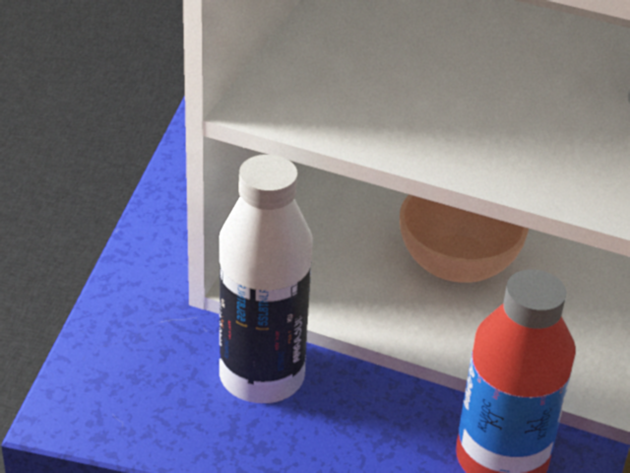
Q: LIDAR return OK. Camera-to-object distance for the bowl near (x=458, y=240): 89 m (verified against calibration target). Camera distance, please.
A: Roughly 89.2 cm. The 89 m figure must have the wrong number or unit.
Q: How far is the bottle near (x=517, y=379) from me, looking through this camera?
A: 70 cm
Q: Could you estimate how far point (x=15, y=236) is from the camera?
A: 205.2 cm
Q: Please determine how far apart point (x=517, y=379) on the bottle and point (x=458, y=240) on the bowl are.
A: 20.4 cm
